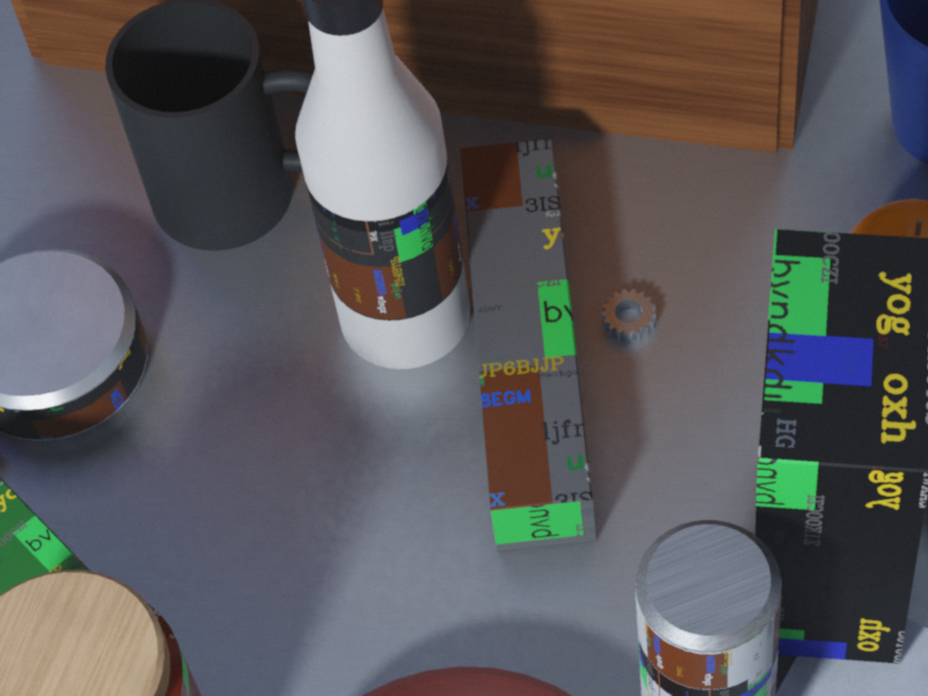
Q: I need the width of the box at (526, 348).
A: 4.2 cm.
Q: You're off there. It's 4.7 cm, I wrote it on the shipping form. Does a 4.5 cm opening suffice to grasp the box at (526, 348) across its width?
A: No.
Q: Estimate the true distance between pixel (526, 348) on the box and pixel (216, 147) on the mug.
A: 18.3 cm.
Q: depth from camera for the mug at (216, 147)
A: 114.5 cm.
